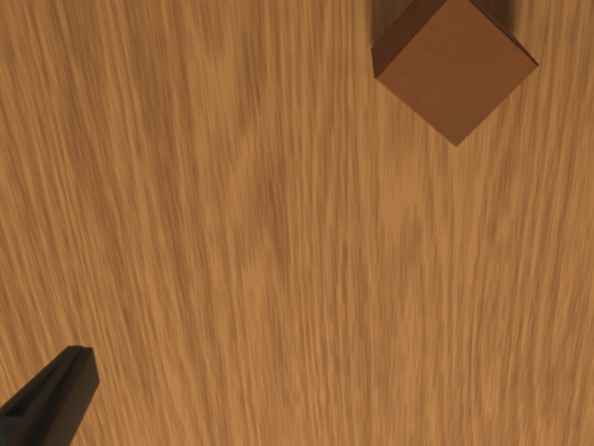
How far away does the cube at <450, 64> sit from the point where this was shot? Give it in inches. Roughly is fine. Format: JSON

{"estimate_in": 8}

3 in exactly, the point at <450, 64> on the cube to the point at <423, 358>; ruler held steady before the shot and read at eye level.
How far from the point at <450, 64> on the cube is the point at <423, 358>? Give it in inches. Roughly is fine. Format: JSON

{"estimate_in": 3}

